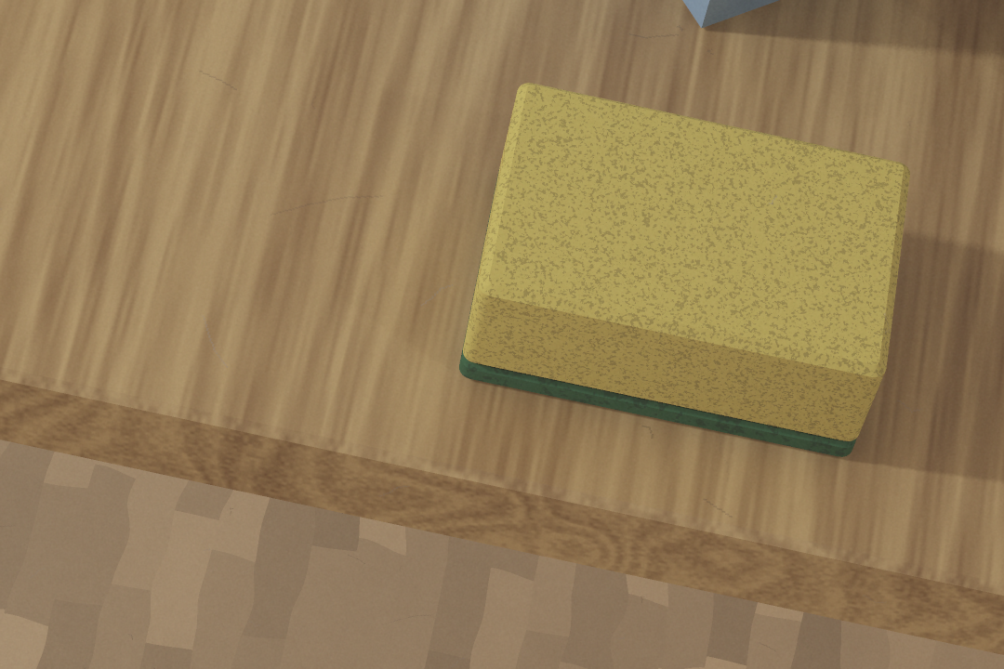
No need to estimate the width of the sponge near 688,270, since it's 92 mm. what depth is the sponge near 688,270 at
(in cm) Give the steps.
Physical span: about 9.2 cm (given)
Opposite edges: (487, 228), (893, 313)
Span in the image = sqrt((893 - 487)^2 + (313 - 228)^2) = 415 px
Focal length: about 3640 px
Depth = focal length * physical span / span in the image = 3640 * 9.2 / 415 = 80.7 cm
